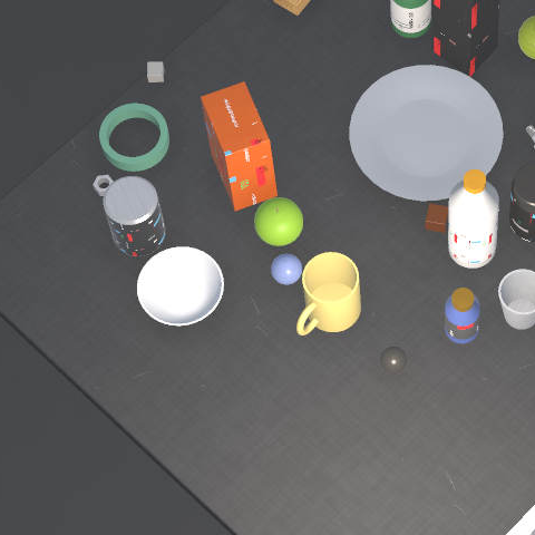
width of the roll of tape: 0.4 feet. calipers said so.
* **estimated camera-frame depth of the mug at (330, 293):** 12.9 feet.
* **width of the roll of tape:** 0.4 feet.
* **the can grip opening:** 0.3 feet.
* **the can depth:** 12.6 feet.
